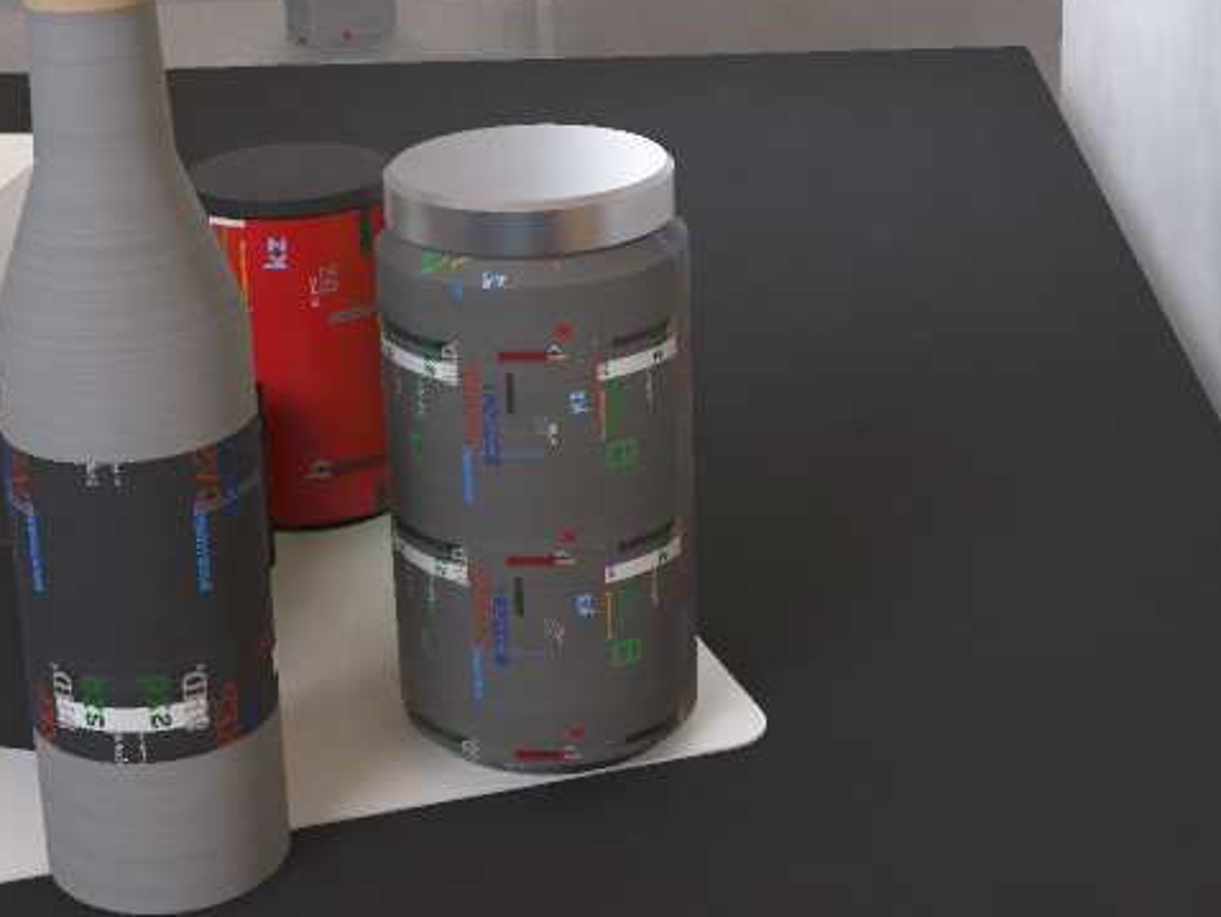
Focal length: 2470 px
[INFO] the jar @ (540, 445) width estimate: 7.6 cm
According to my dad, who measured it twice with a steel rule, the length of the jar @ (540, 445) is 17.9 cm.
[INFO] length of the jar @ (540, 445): 17.9 cm
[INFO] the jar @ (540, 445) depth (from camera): 65.2 cm
